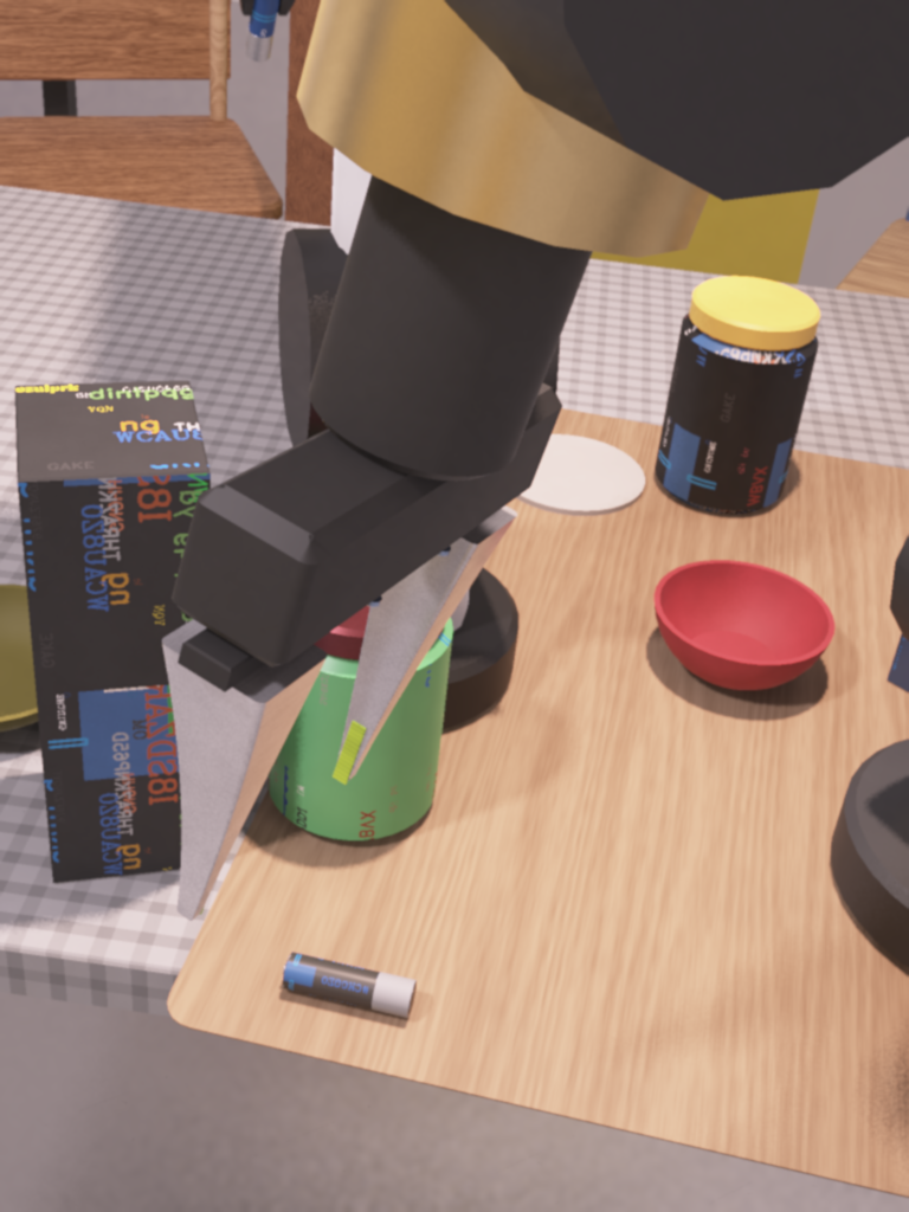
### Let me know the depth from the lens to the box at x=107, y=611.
21.7 inches

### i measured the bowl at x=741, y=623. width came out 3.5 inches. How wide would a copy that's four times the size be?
14 inches

